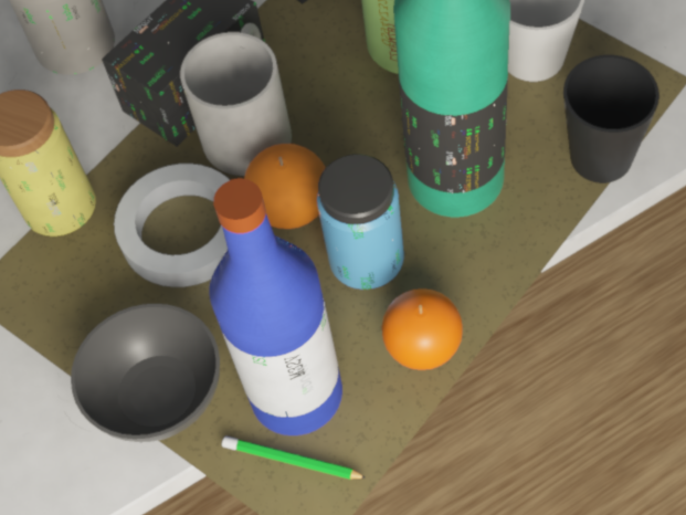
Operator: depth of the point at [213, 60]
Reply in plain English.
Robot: 114.3 centimeters or so.
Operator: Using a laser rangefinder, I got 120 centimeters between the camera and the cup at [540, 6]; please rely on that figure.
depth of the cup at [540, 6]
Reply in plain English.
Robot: Depth: 120 centimeters.
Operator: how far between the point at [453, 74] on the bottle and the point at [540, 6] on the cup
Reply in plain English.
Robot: 28.5 centimeters
